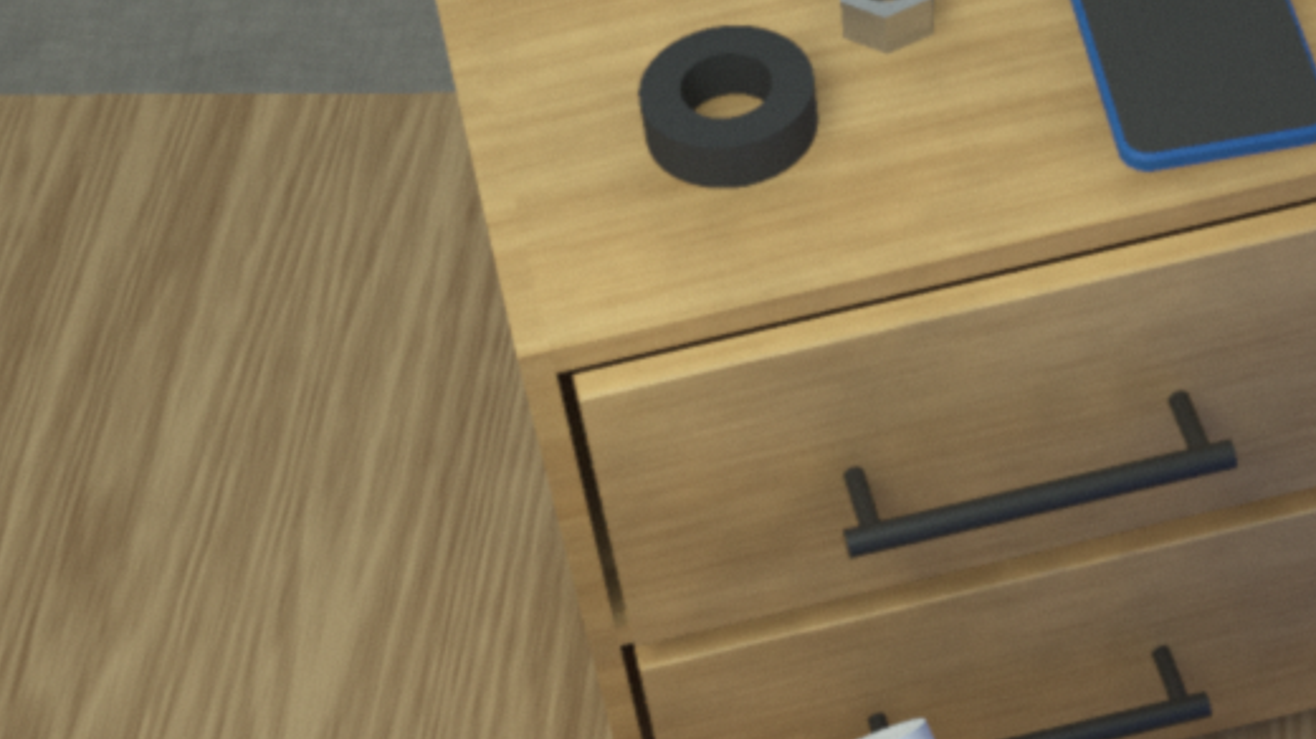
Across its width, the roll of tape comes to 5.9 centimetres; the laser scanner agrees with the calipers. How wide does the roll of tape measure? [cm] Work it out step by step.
Real size ≈ 5.9 cm, as given
There's nothing to calculate: the width is 5.9 cm.
